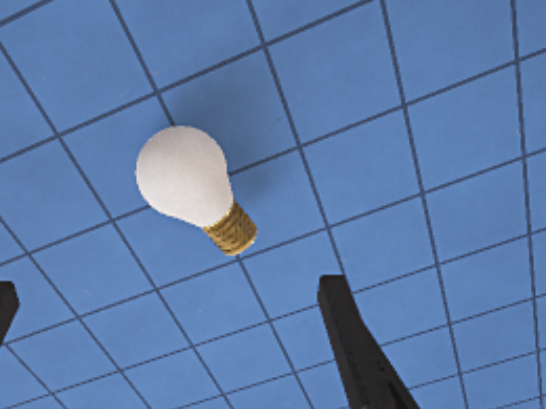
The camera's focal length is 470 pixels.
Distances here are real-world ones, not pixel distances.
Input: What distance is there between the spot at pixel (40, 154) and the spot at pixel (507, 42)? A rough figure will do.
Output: 17 cm
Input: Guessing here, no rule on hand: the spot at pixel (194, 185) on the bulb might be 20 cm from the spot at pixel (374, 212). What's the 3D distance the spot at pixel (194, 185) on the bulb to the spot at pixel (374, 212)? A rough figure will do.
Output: 9 cm
